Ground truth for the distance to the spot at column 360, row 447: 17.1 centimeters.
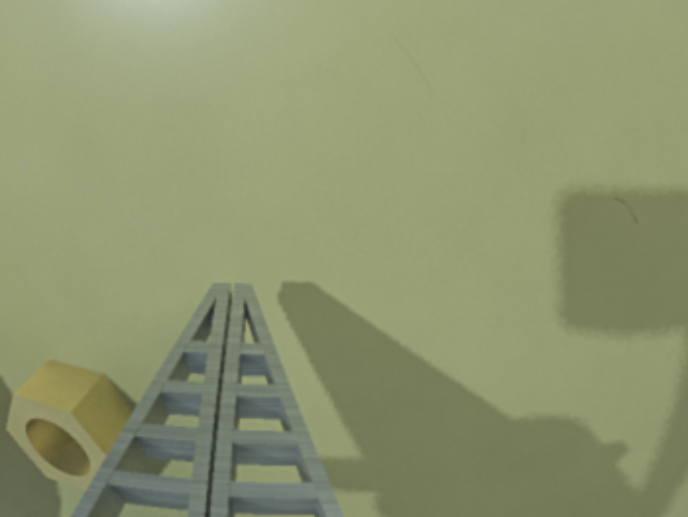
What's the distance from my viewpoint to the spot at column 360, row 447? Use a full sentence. The spot at column 360, row 447 has a depth from the camera of 17.1 centimeters.
